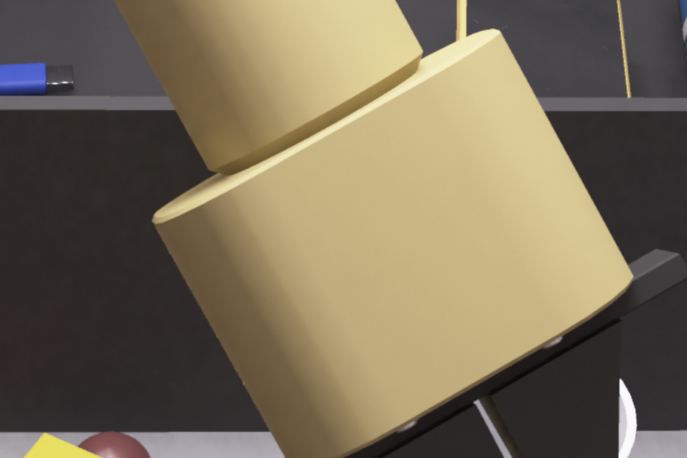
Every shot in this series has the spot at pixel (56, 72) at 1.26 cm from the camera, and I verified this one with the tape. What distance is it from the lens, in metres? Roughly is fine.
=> About 1.26 m, going by the photo. Is 1.26 cm a typo?
